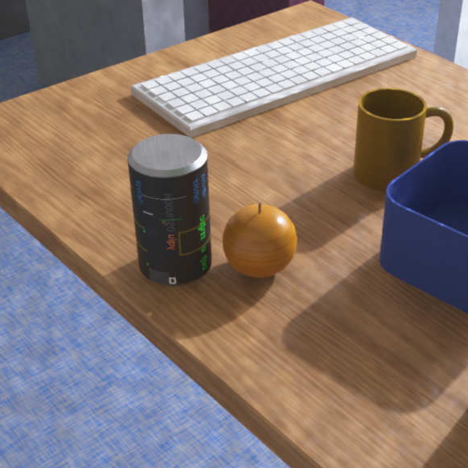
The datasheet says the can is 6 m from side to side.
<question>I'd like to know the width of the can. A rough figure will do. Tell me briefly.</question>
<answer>About 6 cm, going by the photo. Is 6 m a typo?</answer>
